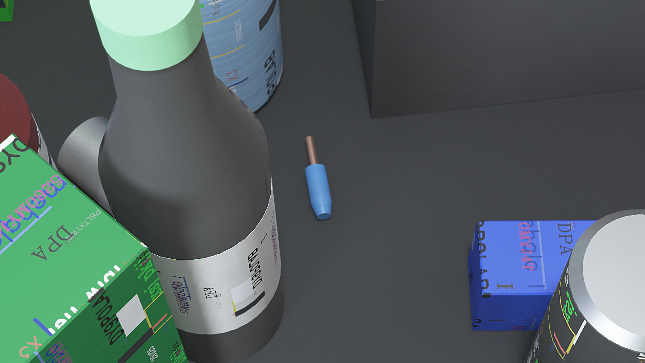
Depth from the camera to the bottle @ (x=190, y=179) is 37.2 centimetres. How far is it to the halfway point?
18.6 centimetres

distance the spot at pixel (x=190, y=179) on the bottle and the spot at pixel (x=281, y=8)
24.7 centimetres

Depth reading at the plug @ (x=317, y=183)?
54 centimetres

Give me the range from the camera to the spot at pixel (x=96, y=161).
52.2 centimetres

